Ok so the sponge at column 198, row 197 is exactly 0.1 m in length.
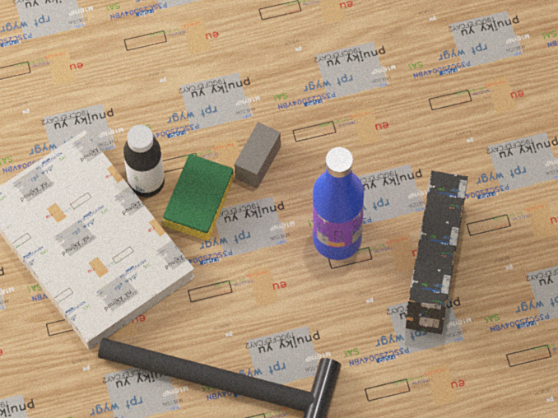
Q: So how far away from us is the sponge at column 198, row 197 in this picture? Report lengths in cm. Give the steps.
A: Physical span = 10.0 cm, as given
Opposite edges: (184, 232), (213, 161)
Apparent span = sqrt((213 - 184)^2 + (232 - 161)^2) = 77 px
Focal length: about 2550 px
Depth = focal length * physical span / apparent span = 2550 * 10.0 / 77 = 331.2 cm
